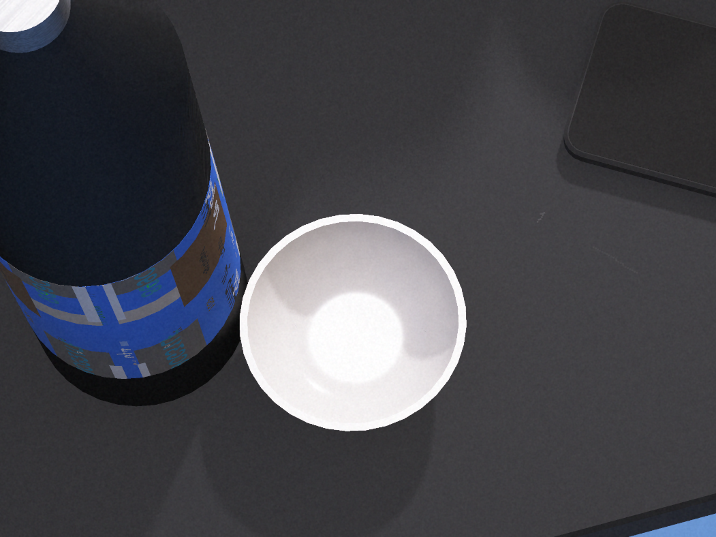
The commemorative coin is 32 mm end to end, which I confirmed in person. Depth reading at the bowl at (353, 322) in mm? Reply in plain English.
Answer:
Estimated at 1108 mm.
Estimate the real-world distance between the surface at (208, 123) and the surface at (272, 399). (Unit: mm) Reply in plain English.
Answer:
I get 133 mm.
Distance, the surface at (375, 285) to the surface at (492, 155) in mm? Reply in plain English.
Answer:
Roughly 75 mm in a straight line.
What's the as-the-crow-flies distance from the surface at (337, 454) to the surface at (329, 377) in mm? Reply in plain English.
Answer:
Roughly 31 mm.
